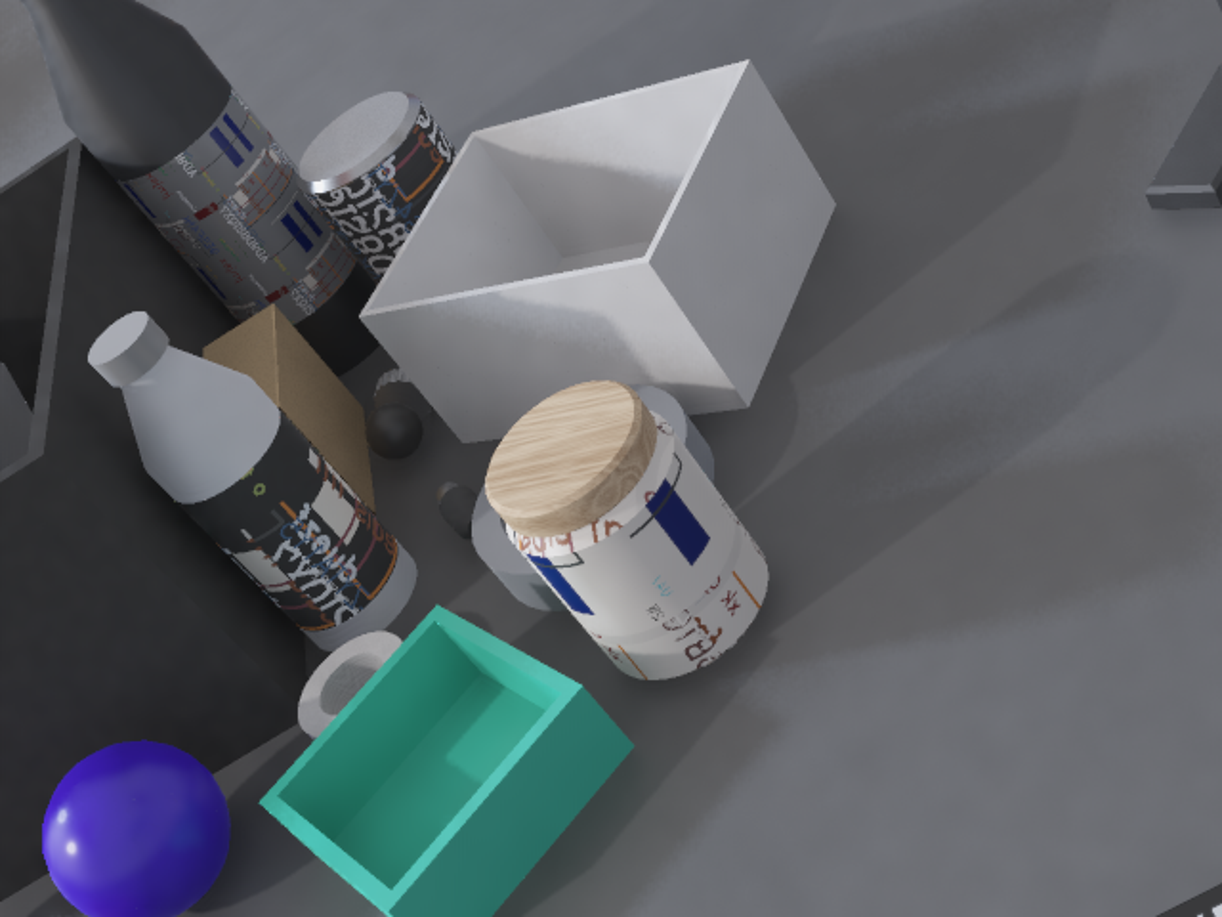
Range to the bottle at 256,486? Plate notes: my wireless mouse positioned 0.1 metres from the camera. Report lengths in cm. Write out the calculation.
True size ≈ 17.4 cm
Edge pixels: (108, 331), (390, 622)
Apparent size = √((390 − 108)² + (622 − 331)²) = 405 px
Focal length ≈ 1880 px
Distance = focal length × true size ÷ apparent size = 1880 × 17.4 ÷ 405 = 80.8 cm
